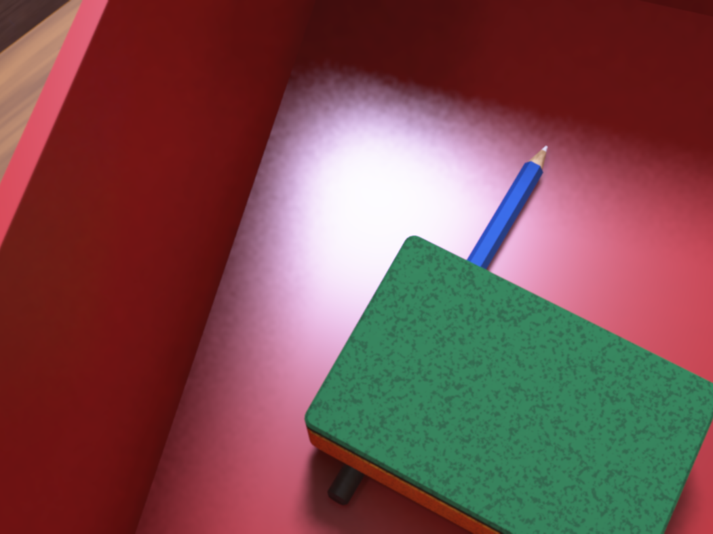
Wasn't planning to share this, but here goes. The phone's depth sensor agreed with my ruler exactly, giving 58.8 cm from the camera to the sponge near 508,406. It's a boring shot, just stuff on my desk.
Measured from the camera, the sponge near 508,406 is 58.8 cm away.
